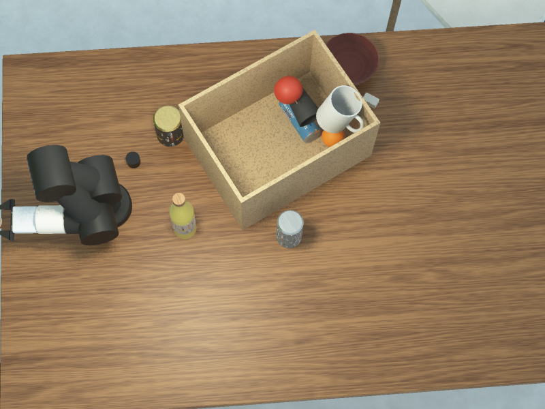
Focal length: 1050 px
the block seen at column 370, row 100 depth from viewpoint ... 9 feet
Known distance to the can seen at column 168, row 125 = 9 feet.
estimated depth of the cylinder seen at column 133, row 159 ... 9 feet
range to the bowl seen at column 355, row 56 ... 10 feet
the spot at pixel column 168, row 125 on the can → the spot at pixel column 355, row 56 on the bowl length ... 2 feet
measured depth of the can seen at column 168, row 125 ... 9 feet
